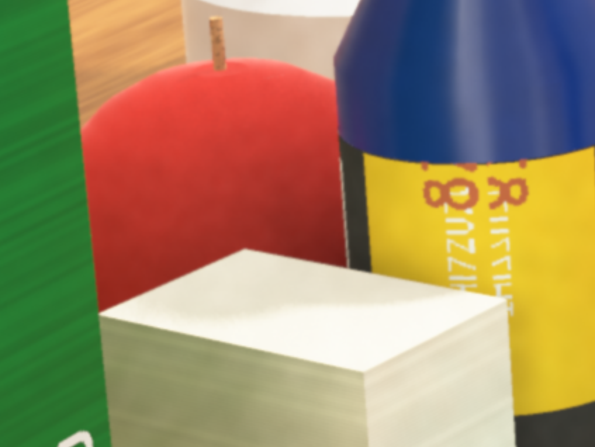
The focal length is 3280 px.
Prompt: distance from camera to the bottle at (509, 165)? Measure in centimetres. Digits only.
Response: 53.8

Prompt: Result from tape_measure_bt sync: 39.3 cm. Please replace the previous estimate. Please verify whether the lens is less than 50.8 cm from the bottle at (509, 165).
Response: Yes.

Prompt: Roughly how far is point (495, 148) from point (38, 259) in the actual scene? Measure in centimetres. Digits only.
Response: 10.3

